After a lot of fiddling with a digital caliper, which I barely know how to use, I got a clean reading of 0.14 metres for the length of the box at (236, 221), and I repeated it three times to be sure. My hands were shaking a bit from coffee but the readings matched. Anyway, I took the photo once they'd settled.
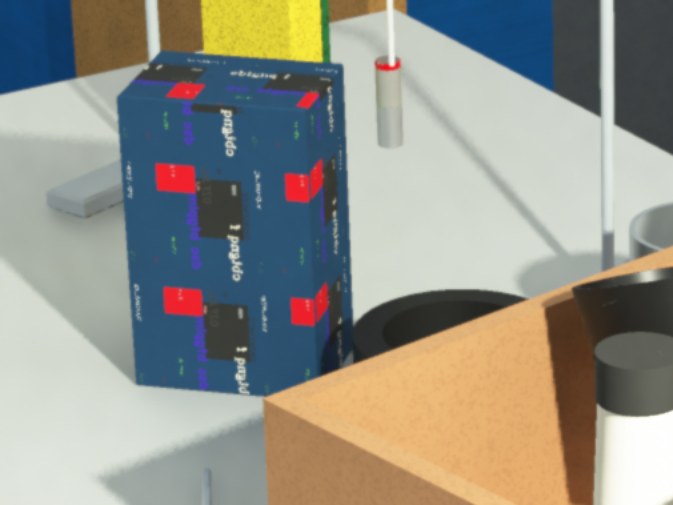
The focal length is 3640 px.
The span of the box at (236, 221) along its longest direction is 0.14 metres.
